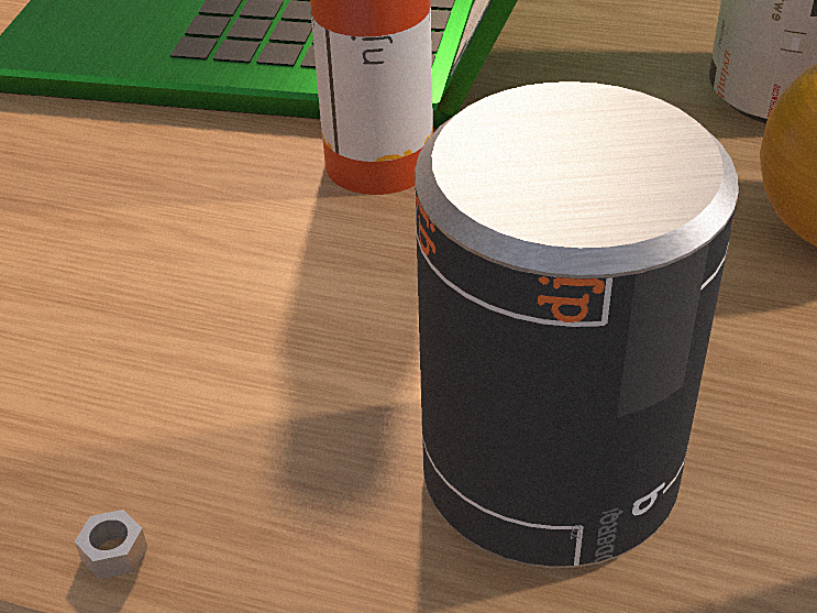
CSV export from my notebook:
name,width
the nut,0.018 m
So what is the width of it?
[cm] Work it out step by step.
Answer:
Real size ~ 1.8 cm, as given
There's nothing to calculate: the width is 1.8 cm.
